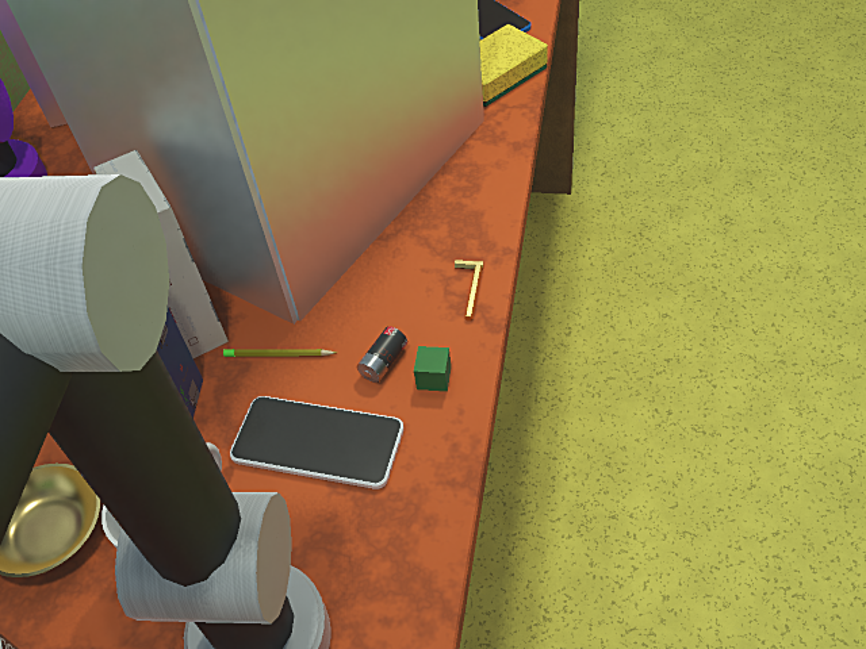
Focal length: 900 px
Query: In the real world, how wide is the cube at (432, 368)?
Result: Roughly 3.2 cm.
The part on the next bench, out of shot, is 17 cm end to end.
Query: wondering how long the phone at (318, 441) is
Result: Roughly 14.6 cm.
